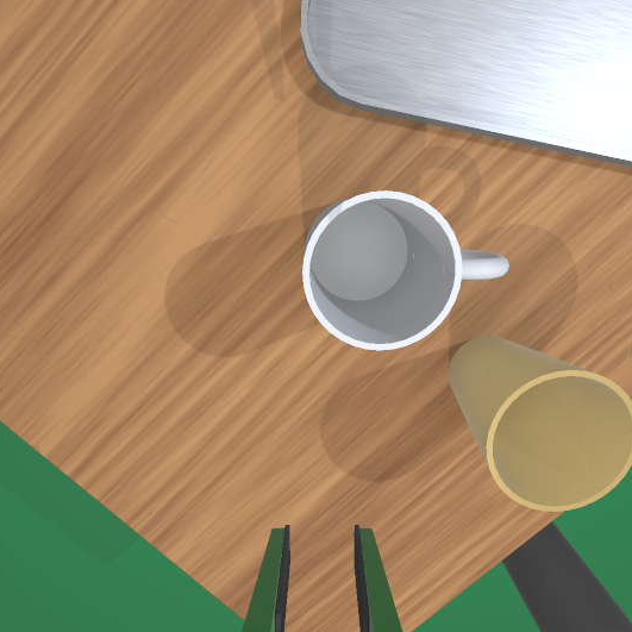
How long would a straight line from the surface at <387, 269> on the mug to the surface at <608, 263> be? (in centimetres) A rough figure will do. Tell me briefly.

Around 15 centimetres.

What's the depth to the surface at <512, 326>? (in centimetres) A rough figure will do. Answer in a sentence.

The camera is 33 centimetres from the surface at <512, 326>.

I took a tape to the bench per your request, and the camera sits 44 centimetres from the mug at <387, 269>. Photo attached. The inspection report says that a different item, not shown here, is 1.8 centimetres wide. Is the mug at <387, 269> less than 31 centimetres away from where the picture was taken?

nope

